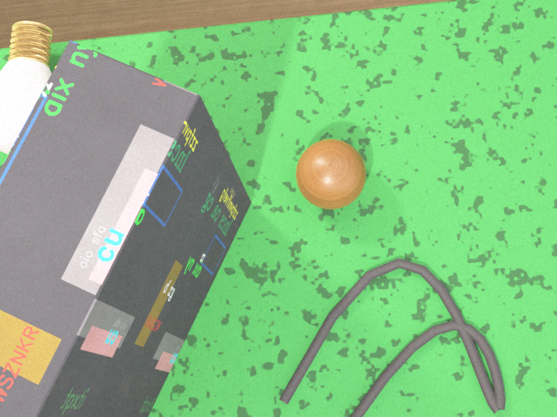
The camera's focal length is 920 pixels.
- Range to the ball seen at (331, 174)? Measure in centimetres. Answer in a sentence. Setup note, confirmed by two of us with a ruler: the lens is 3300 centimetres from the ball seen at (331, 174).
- Roughly 53.8 centimetres. The 3300 centimetres figure must have the wrong number or unit.
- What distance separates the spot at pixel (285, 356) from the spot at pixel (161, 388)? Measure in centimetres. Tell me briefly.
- Around 7.8 centimetres, point to point.
